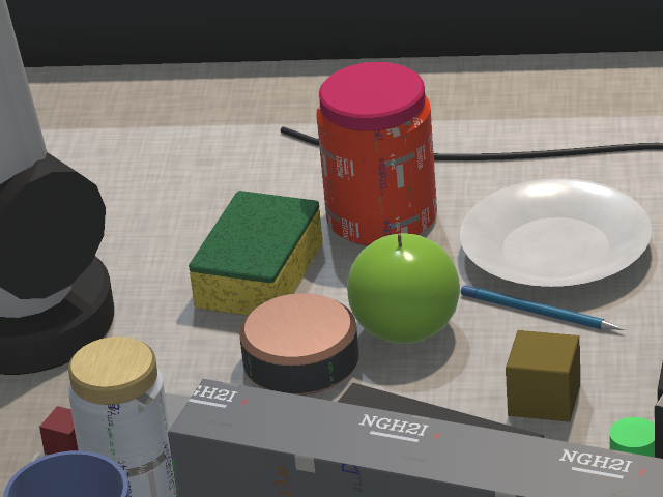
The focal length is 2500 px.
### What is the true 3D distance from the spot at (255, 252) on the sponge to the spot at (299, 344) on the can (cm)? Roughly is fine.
12 cm

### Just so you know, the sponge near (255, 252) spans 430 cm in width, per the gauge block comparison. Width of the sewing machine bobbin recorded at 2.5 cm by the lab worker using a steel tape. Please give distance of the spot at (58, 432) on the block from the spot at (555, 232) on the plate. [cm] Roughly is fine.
43 cm

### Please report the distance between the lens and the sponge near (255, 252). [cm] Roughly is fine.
188 cm

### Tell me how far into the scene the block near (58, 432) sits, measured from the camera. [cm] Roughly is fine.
175 cm

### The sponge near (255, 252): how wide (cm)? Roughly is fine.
That 430 cm doesn't fit this picture. I'd estimate 8 cm.

